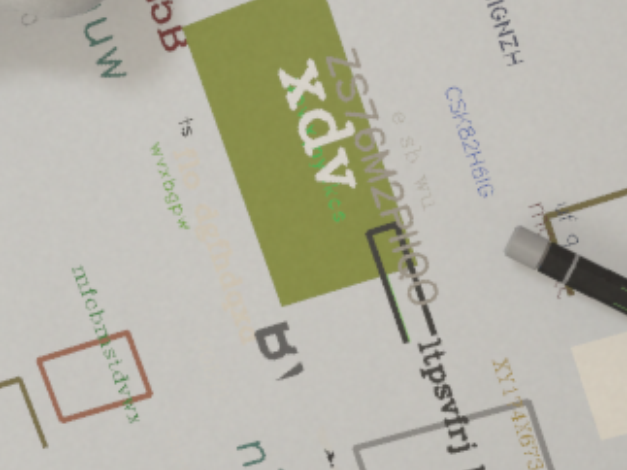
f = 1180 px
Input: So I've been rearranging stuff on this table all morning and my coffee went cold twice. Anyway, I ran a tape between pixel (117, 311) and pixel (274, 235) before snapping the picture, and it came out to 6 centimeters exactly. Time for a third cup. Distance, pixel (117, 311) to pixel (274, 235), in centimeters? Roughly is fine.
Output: 6
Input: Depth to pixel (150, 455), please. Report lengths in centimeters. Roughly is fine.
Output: 39
